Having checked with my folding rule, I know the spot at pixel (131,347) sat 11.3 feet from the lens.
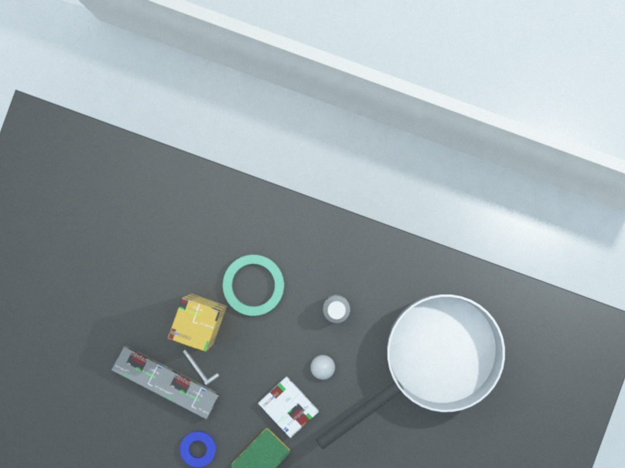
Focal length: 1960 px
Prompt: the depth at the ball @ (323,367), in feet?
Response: About 11.2 feet

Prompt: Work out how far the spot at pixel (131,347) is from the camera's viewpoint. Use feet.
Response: 11.3 feet

